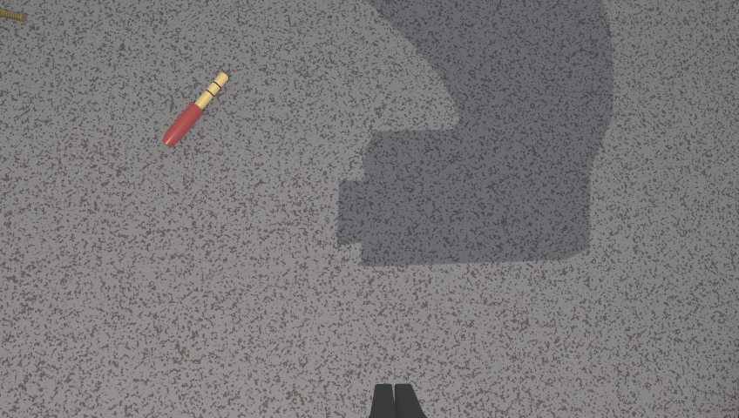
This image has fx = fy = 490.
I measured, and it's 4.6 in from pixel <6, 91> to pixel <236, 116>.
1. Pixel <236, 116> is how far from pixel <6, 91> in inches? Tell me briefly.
Straight line: 4.6 in.
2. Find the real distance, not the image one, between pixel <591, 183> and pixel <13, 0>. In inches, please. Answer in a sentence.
It comes to 12.9 in.
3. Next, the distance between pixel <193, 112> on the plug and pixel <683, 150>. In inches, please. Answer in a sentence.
It comes to 10.6 in.
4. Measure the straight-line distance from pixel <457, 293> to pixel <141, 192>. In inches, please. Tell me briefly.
Straight line: 6.6 in.
